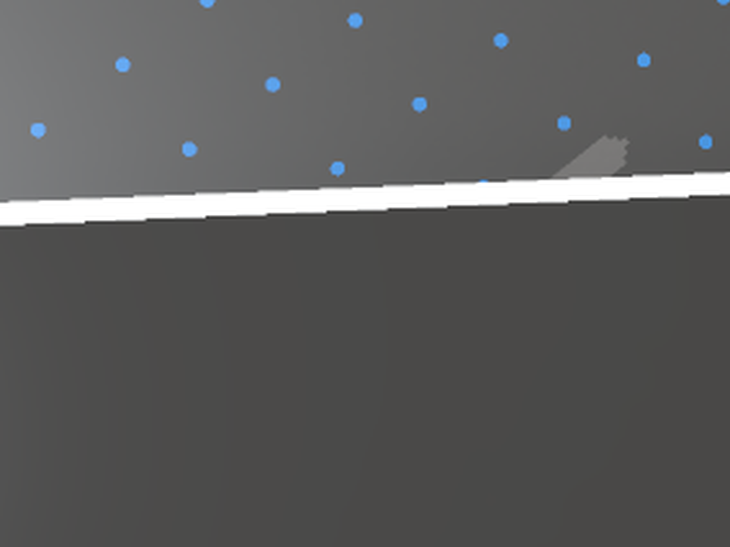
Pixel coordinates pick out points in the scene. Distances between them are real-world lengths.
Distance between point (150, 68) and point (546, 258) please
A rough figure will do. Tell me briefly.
I get 4 cm.
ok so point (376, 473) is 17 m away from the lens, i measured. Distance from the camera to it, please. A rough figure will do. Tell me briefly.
17 m can't be right. It looks like about 17 cm.
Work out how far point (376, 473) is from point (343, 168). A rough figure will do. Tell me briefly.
Approximately 3 cm.
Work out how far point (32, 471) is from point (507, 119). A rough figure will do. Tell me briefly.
I get 5 cm.
